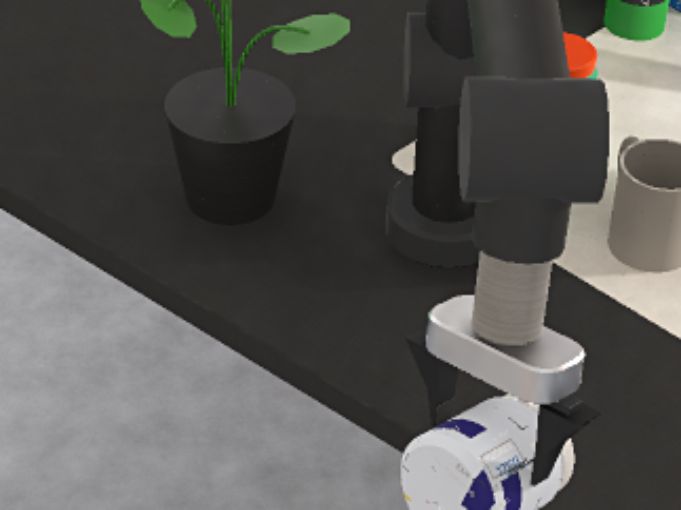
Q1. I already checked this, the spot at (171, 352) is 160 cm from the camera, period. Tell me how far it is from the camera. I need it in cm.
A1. 160 cm

